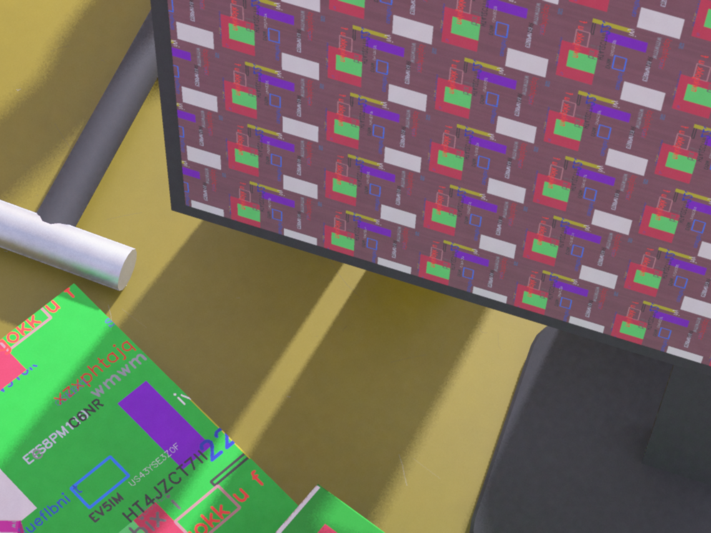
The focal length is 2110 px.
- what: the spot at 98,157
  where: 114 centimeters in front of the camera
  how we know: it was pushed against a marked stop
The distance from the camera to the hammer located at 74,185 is 113 centimeters.
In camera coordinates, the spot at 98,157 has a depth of 114 centimeters.
